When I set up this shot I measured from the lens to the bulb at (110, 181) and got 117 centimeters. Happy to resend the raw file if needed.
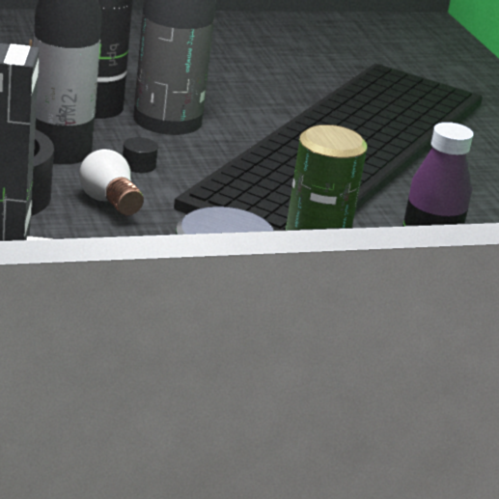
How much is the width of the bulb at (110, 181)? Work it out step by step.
Depth ≈ 117.0 cm (as stated)
Edges: (103, 200), (125, 160)
Apparent size = sqrt((125 - 103)^2 + (200 - 160)^2) = 46 px
Focal length ≈ 1440 px
Physical size = depth * apparent size / focal length = 117.0 * 46 / 1440 = 3.7 cm
